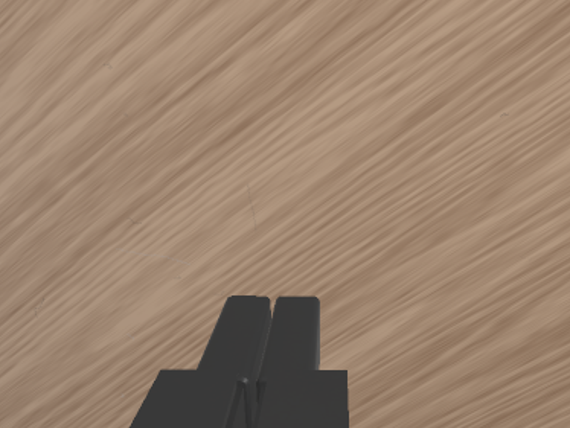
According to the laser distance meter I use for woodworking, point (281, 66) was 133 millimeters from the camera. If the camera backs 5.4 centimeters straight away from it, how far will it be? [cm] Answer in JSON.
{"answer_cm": 18.7}
